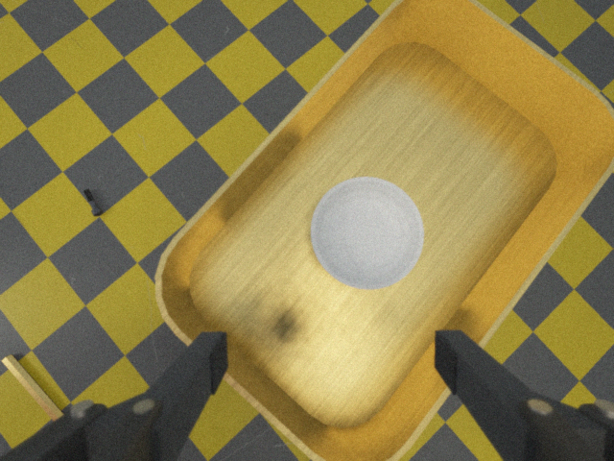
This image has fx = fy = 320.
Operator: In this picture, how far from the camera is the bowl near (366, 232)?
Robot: 22.7cm.
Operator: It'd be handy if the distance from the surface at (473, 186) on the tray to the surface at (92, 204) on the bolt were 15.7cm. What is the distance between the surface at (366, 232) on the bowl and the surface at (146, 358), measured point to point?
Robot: 17.3cm.
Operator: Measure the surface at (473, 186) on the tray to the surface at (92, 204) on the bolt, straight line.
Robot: 27.3cm.
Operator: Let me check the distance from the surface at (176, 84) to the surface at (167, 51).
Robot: 2.8cm.
